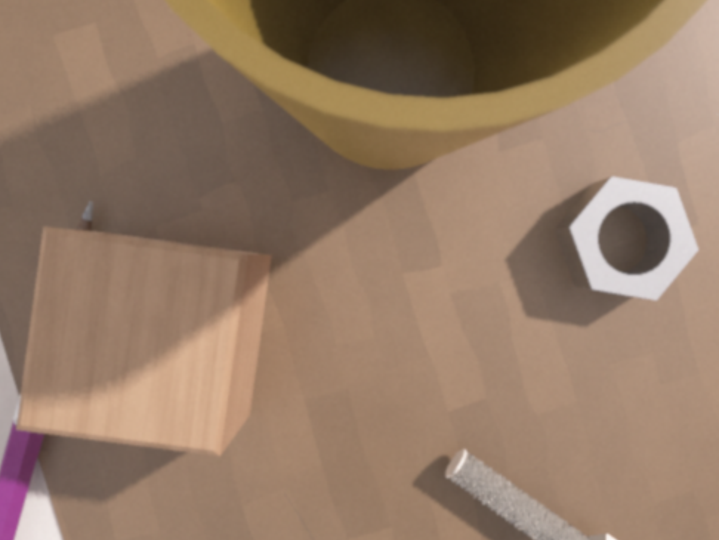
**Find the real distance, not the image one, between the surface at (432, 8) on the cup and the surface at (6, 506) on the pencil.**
15.2 cm.

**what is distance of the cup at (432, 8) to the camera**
16.9 cm.

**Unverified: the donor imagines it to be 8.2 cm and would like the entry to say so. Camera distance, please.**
16.9 cm.

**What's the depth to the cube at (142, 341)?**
13.6 cm.

